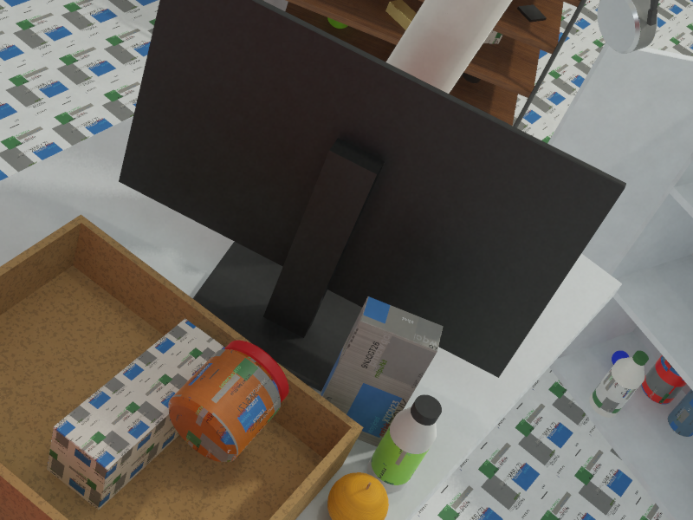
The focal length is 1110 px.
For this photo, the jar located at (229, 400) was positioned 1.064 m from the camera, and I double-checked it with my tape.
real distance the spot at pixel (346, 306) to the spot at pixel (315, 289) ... 0.119 m
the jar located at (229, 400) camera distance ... 1.064 m
